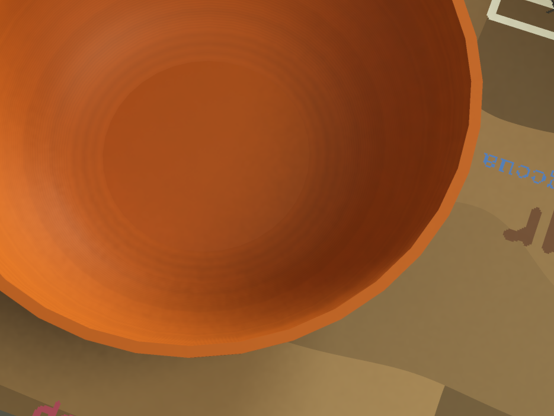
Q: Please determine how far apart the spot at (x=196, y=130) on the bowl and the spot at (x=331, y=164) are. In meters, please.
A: 0.041 meters
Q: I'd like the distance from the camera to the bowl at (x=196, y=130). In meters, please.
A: 0.451 meters
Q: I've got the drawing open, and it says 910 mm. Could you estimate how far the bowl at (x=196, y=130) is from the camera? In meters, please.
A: 0.91 meters
